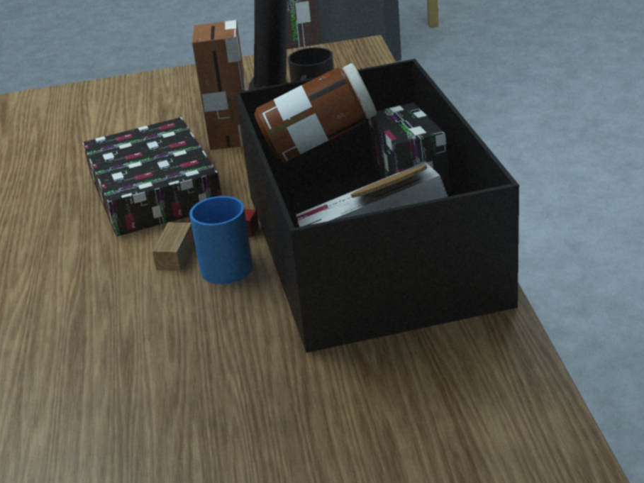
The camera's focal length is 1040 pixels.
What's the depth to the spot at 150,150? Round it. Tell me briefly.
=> Approximately 62 inches.
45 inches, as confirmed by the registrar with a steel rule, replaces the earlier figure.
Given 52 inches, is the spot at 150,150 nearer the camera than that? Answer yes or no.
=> Yes.
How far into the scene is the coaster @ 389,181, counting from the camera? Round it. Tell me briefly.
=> The depth is 35 inches.
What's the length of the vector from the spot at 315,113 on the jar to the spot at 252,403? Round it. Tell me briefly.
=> Straight line: 11 inches.
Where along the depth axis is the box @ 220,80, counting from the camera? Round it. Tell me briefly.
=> The depth is 46 inches.
